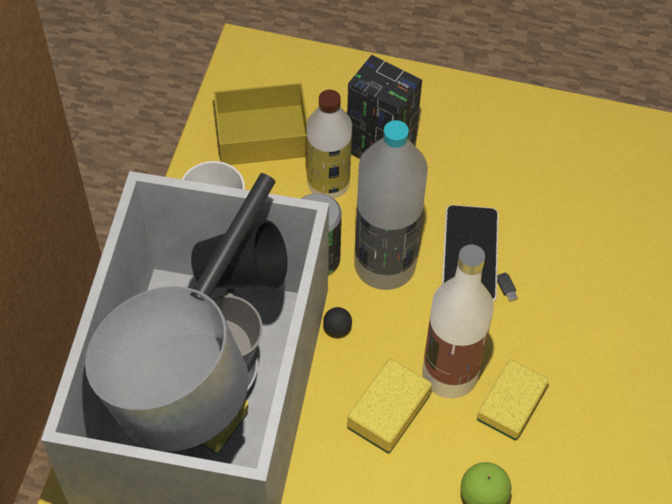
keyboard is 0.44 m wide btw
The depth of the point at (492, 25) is 3.37 m.
